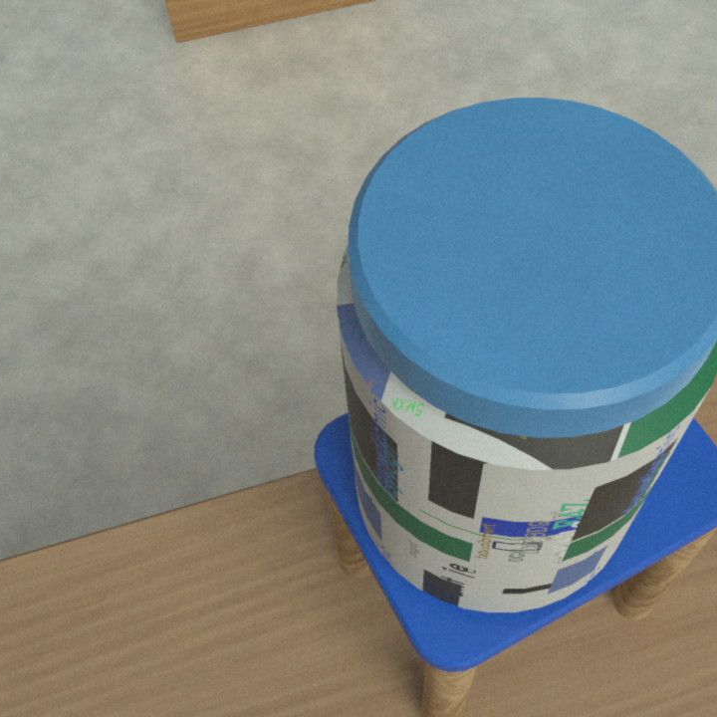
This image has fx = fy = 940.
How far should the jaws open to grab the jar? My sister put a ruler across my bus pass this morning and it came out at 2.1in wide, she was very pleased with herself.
The physical width of the jar comes out to 2.9in.
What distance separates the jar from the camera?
Along the camera's viewing axis, the jar is 6.5in out.
